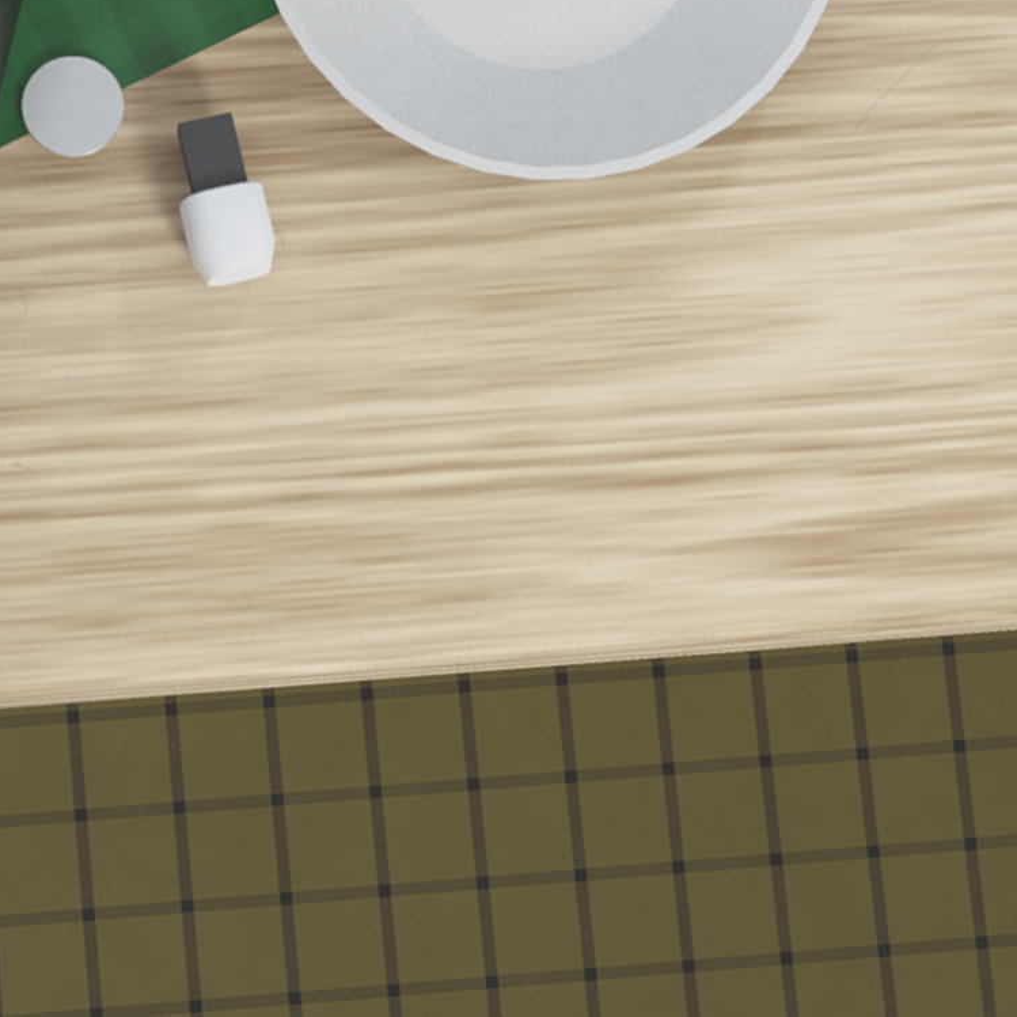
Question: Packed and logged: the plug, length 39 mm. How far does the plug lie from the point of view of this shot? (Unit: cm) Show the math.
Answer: Real size ~ 3.9 cm, as given
Edges: (202, 119), (240, 280)
Apparent size = sqrt((240 - 202)**2 + (280 - 119)**2) = 165 px
Focal length ~ 3830 px
Depth = focal length * real size / apparent size = 3830 * 3.9 / 165 = 90.5 cm
